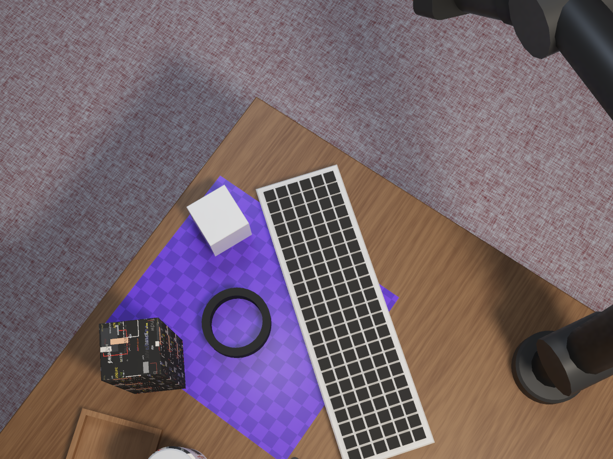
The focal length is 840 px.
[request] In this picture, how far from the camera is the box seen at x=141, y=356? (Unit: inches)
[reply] 40.4 inches
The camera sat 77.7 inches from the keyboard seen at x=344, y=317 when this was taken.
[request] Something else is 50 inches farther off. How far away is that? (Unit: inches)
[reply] 127.7 inches
